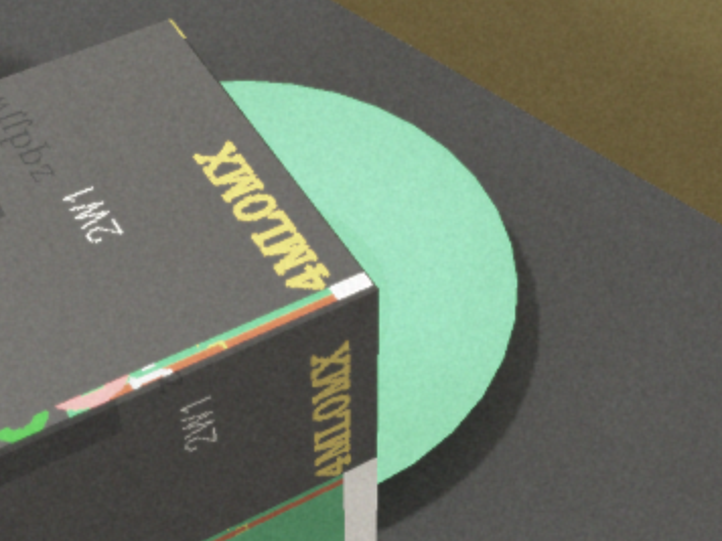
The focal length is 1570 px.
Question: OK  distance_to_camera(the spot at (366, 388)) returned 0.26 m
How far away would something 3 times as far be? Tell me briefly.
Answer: Going by the figure you gave, it's 0.78 m.

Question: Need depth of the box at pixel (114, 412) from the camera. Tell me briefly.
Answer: The depth is 0.229 m.

